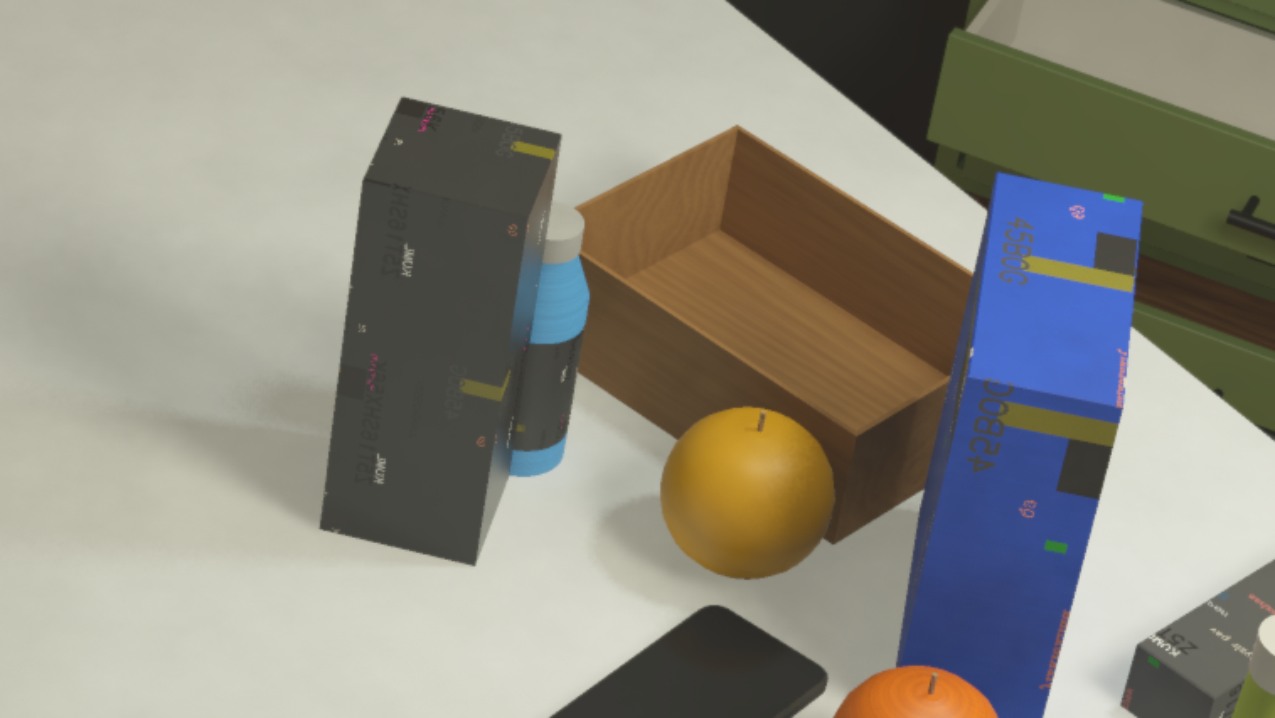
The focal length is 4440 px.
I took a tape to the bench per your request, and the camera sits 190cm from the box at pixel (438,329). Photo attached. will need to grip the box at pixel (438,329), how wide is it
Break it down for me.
Depth = 190.0 cm (your figure)
Endpoints: (346, 317), (528, 345)
Apparent span = sqrt((528 - 346)**2 + (345 - 317)**2) = 184 px
Actual span = depth * apparent span / focal length = 190.0 * 184 / 4440 = 7.9 cm
